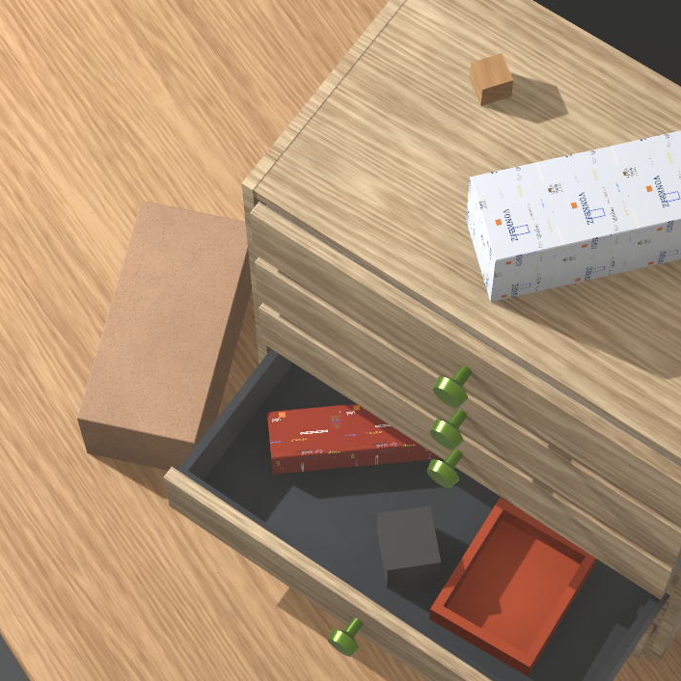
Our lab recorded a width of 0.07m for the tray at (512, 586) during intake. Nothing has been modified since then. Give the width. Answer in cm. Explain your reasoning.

Actual size = 7.0 cm (from the question)
No estimate is needed, so the answer is 7.0 cm.
